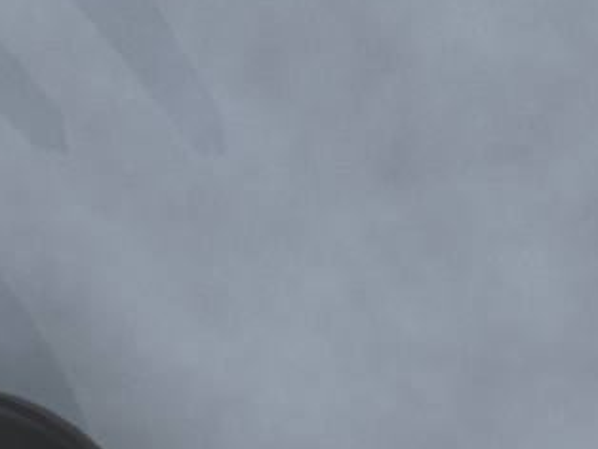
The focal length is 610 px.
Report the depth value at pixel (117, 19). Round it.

about 19 cm

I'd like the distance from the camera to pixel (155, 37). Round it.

about 19 cm

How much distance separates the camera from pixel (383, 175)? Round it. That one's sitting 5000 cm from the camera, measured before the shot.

I think there's been a mix-up: it looks like 19 cm, not 5000 cm.

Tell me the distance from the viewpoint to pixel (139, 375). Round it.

about 21 cm

